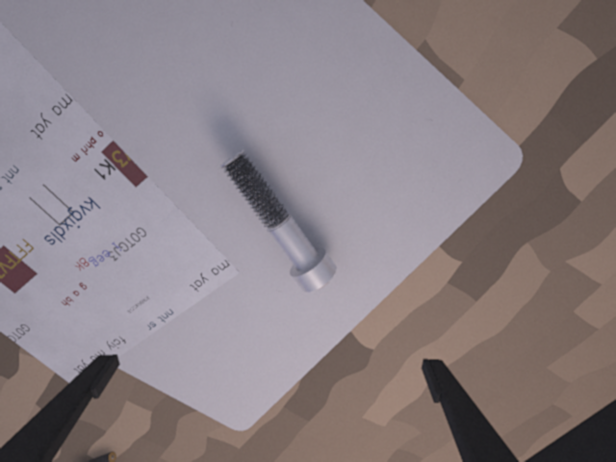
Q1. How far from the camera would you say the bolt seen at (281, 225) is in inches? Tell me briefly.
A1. About 9.4 inches.

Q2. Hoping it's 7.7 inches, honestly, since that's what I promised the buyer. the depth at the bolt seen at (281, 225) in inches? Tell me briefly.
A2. 9.4 inches or so.

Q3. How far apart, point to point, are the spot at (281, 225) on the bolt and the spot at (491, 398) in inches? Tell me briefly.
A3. About 10.1 inches apart.

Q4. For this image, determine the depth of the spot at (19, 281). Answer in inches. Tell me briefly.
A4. I'd estimate 11.6 inches.

